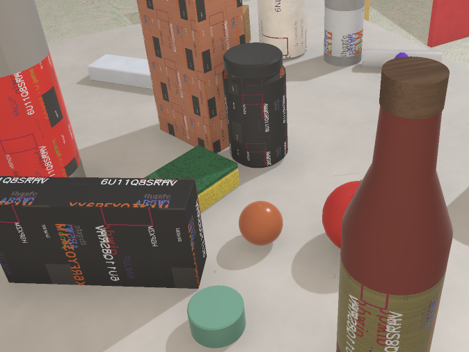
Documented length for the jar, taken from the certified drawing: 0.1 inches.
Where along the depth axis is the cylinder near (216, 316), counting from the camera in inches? Around 15.4 inches.
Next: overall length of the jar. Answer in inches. Roughly 5.2 inches. The 0.1 inches figure must have the wrong number or unit.
